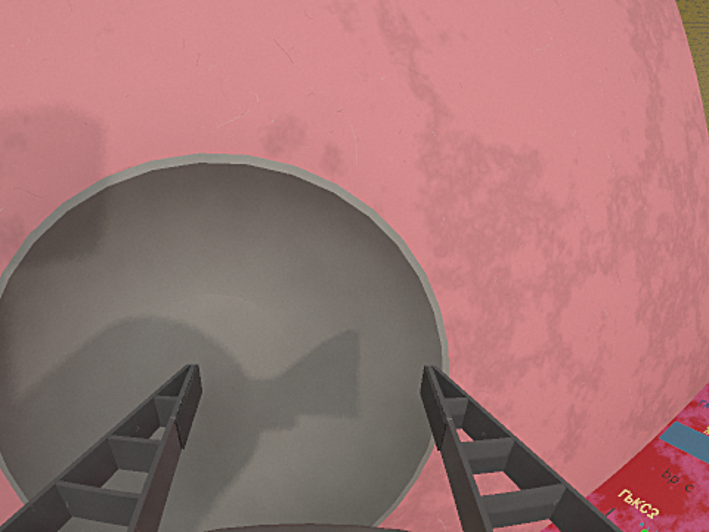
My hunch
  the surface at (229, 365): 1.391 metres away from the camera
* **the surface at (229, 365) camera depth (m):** 0.186
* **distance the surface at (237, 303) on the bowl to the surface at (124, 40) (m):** 0.12
